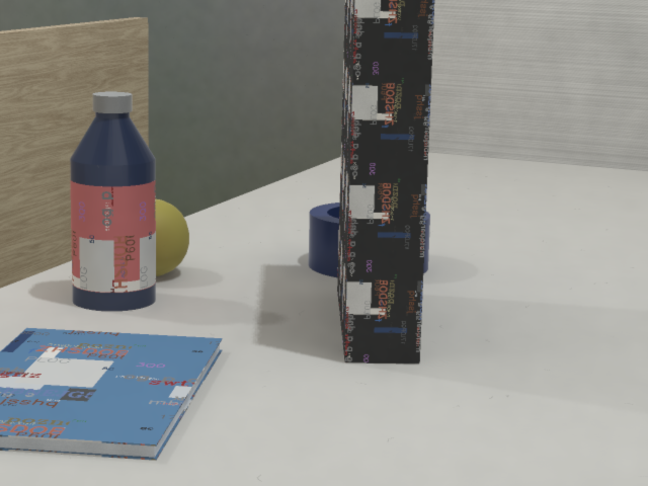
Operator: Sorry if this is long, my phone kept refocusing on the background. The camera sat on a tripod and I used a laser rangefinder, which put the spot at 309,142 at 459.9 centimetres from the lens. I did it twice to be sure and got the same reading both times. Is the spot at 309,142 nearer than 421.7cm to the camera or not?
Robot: no
